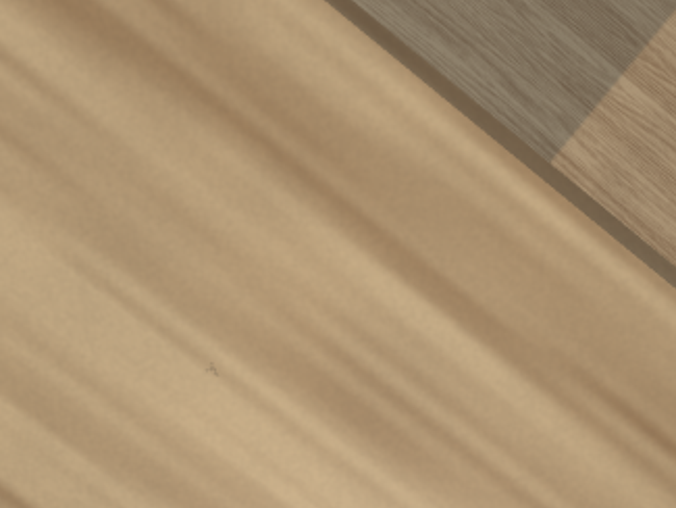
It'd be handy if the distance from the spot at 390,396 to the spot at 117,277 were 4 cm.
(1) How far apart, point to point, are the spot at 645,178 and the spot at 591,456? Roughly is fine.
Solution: About 94 cm.
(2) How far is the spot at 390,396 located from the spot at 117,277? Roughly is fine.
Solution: About 3 cm.
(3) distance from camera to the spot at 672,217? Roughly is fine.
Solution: About 99 cm.
